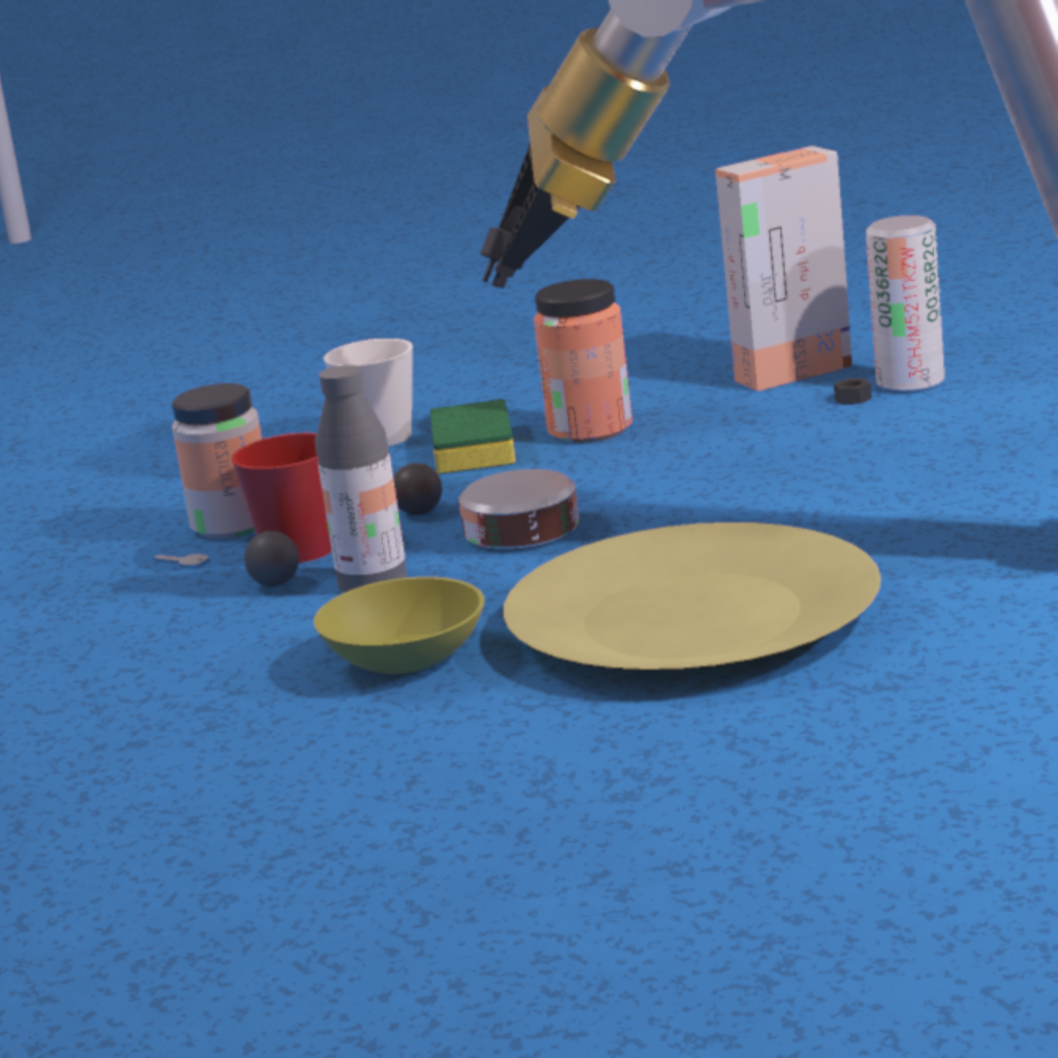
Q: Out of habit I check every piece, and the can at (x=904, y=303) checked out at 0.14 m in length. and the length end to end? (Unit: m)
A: 0.14
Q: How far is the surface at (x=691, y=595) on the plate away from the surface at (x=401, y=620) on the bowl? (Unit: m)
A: 0.19
